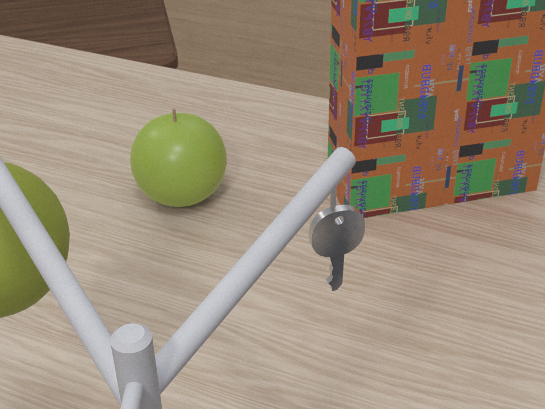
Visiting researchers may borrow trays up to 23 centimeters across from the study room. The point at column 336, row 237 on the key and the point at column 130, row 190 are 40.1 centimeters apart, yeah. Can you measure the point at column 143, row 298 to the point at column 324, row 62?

194.9 centimeters

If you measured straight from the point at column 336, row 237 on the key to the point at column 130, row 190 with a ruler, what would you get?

40.1 centimeters

